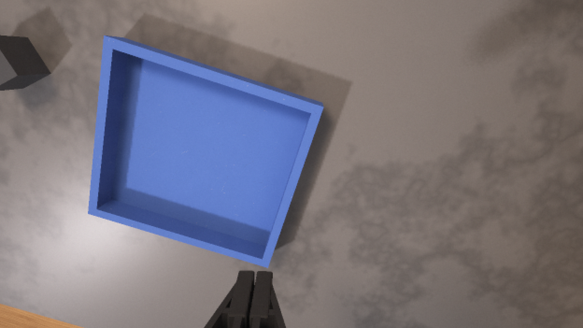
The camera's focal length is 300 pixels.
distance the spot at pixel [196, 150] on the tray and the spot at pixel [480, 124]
204 mm
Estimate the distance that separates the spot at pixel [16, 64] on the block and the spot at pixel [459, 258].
348 mm
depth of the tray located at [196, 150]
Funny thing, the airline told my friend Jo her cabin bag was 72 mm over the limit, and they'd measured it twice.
227 mm
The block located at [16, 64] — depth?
195 mm
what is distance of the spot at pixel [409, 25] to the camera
193 mm
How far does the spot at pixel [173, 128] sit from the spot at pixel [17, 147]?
131 mm
